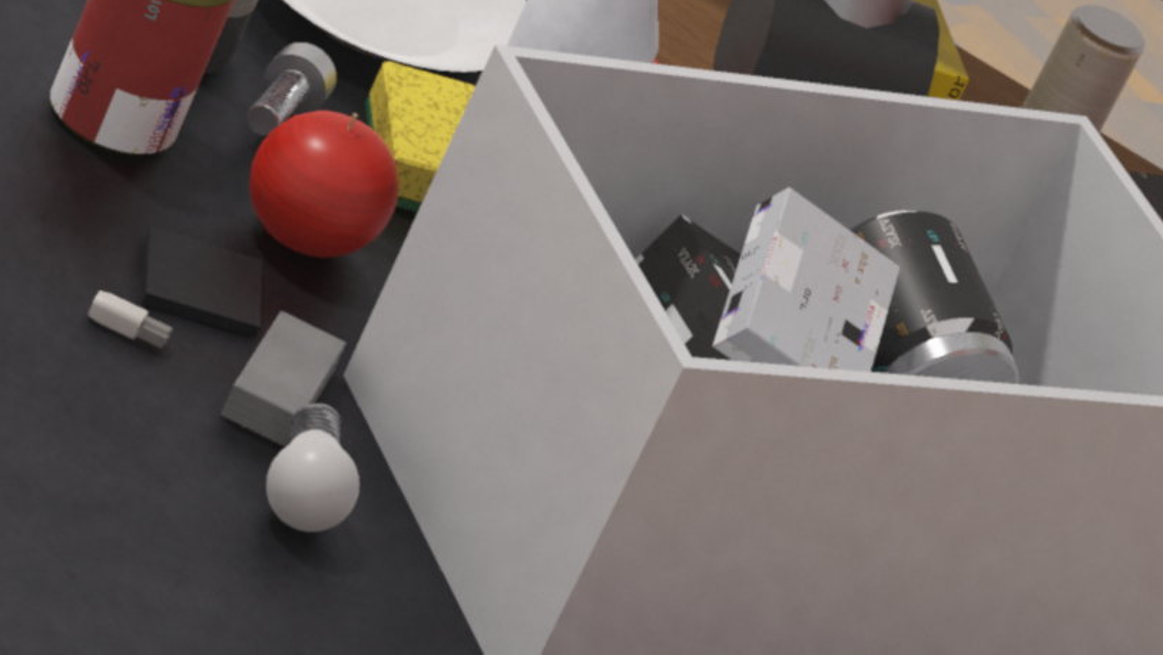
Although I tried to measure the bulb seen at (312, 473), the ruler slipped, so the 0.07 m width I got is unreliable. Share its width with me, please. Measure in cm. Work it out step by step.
Distance: about 240.3 cm
Opposite edges: (281, 453), (358, 488)
Span in pixels = sqrt((358 - 281)^2 + (488 - 453)^2) = 85 px
Focal length: about 4780 px
Actual span = distance * span in pixels / focal length = 240.3 * 85 / 4780 = 4.3 cm
